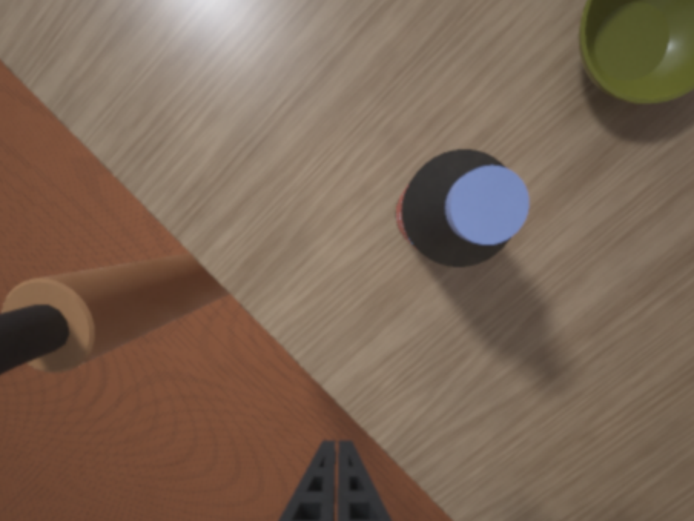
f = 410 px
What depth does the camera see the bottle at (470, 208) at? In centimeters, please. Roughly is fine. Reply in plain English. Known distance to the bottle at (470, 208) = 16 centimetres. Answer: 16 centimetres from the camera.
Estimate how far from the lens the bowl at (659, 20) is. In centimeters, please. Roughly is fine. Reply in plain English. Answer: Depth: 32 centimetres.
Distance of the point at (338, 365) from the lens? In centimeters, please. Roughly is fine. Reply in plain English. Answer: It's 37 centimetres away.
